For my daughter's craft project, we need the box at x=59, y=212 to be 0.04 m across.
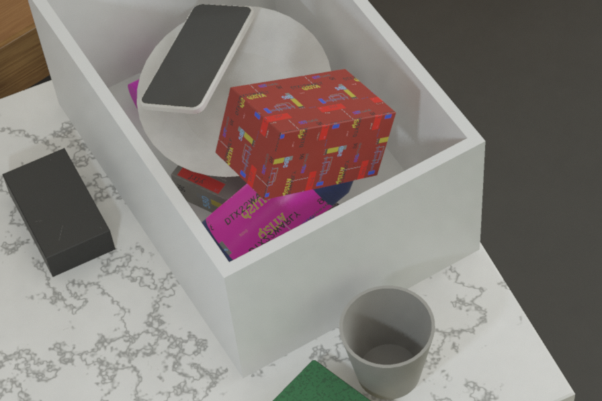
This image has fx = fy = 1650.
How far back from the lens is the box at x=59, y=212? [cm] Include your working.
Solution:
Real span ≈ 6.7 cm
Edge pixels: (27, 228), (90, 195)
Span in the image = sqrt((90 - 27)^2 + (228 - 195)^2) = 71 px
Depth = focal length * real span / span in the image = 1650 * 6.7 / 71 = 155.7 cm
